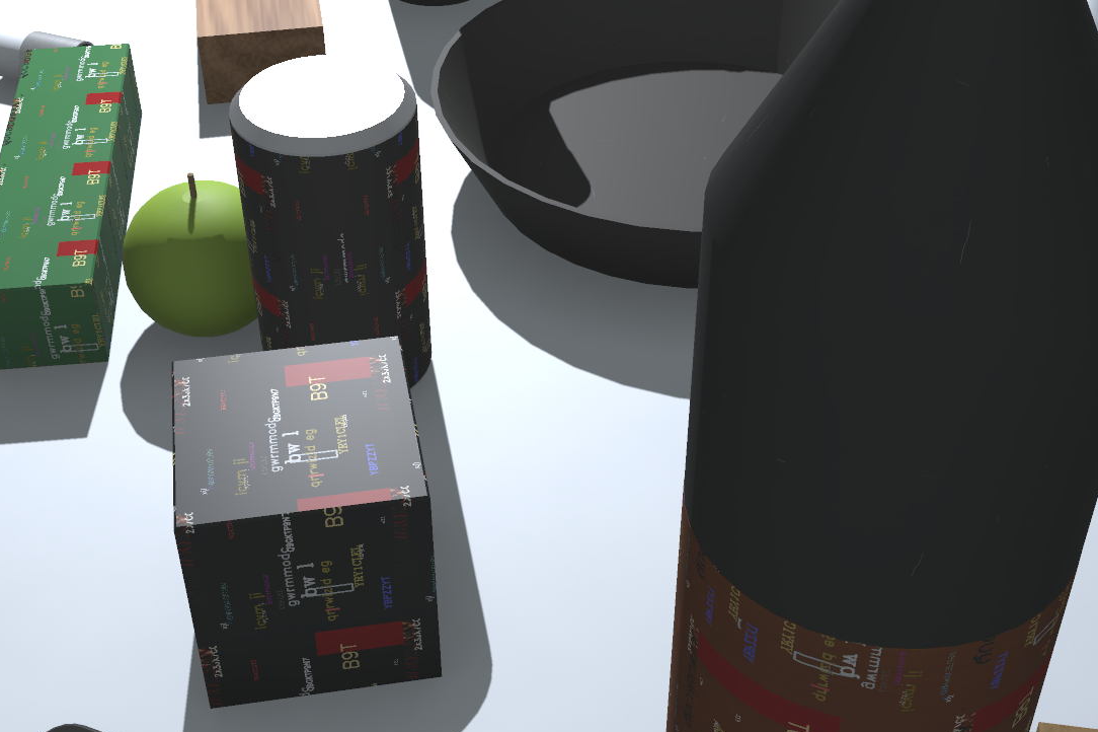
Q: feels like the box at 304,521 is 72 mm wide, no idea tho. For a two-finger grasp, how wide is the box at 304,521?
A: 74 mm
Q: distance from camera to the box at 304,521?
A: 478 mm
